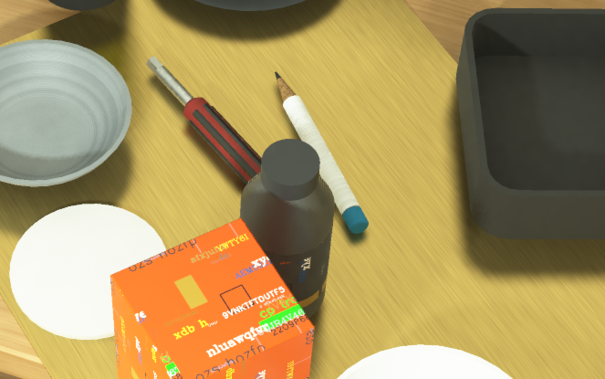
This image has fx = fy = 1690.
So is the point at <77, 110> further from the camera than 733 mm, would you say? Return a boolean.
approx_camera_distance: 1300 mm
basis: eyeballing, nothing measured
True
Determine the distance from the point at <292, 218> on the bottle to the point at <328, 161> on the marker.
132 mm.
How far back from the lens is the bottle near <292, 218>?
873 mm.
